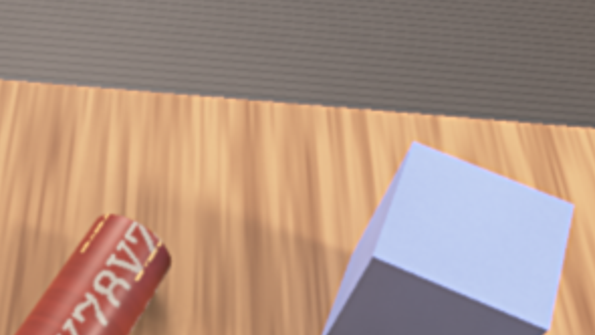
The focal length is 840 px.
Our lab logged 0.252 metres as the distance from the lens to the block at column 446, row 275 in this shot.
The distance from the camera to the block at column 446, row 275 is 0.252 metres.
